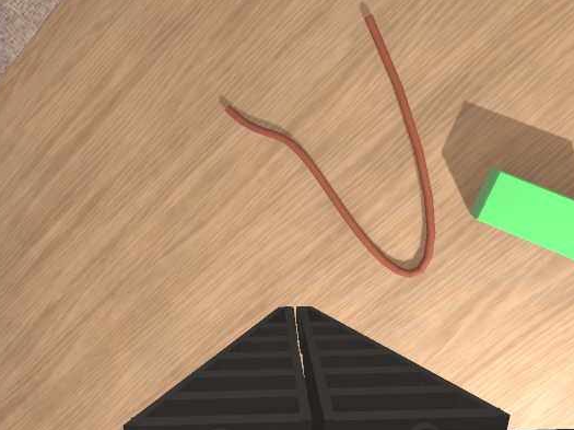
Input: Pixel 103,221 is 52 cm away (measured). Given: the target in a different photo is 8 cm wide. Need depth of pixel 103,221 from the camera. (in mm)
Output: 520
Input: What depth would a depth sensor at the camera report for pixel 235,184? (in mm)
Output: 485
